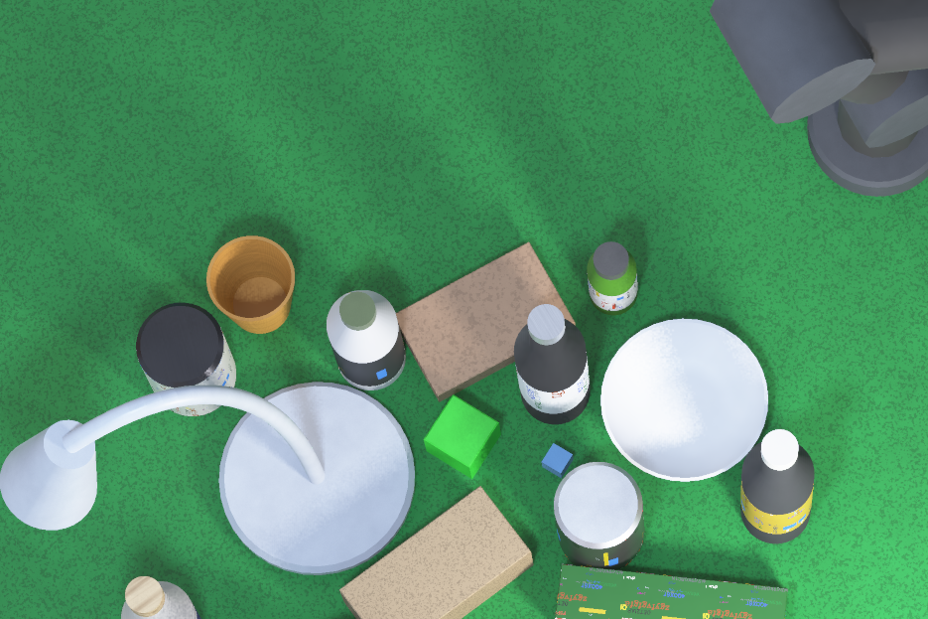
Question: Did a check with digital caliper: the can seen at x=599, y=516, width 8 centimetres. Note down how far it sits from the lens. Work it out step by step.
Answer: Physical size ~ 8.0 cm (from the question)
Endpoints: (555, 516), (643, 516)
Apparent size = 643 - 555 = 88 px
Focal length ~ 4460 px
Distance = focal length * physical size / apparent size = 4460 * 8.0 / 88 = 405.5 cm
